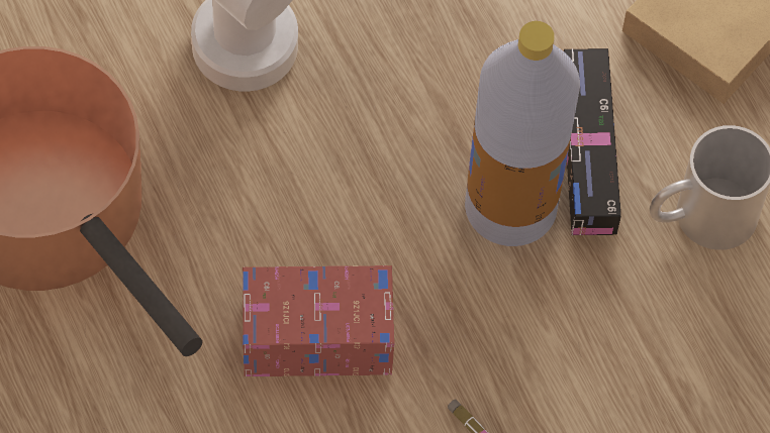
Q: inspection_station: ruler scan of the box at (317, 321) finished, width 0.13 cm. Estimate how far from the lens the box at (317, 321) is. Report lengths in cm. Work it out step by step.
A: 0.13 cm can't be right, so I'll go by the picture.
Physical span ≈ 13.5 cm
Edge pixels: (244, 321), (393, 320)
Apparent span = sqrt((393 - 244)^2 + (321 - 320)^2) = 149 px
Focal length ≈ 2830 px
Distance = focal length * physical span / apparent span = 2830 * 13.5 / 149 = 256.4 cm
